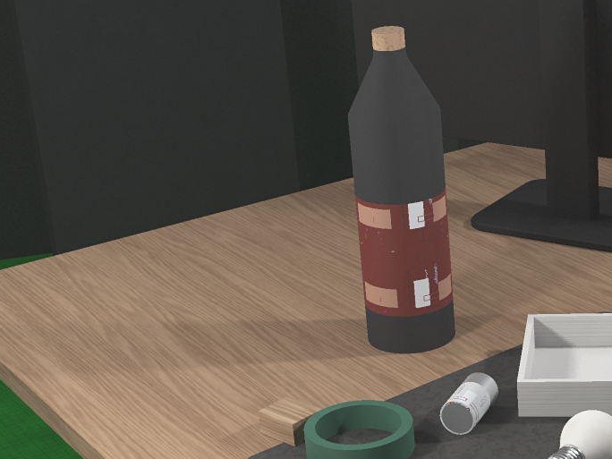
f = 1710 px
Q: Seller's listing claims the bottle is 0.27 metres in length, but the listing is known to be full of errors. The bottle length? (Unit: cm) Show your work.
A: Depth ≈ 162.5 cm
Opposite edges: (388, 26), (410, 353)
Apparent size = sqrt((410 - 388)^2 + (353 - 26)^2) = 328 px
True size = depth * apparent size / focal length = 162.5 * 328 / 1710 = 31.2 cm
